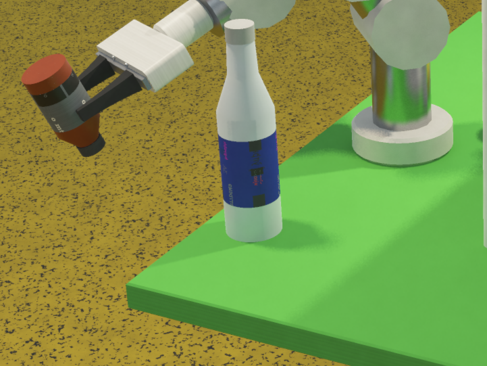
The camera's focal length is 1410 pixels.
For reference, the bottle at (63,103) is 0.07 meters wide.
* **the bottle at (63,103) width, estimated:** 0.07 meters.
